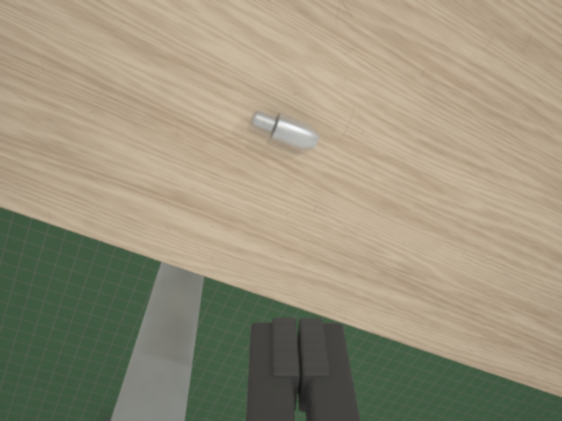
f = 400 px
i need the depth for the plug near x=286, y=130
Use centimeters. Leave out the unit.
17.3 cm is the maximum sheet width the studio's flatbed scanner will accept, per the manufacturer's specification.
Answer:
23.2
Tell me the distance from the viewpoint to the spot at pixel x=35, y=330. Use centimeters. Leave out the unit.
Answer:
111.9
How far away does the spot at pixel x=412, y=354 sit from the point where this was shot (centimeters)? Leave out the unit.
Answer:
129.7
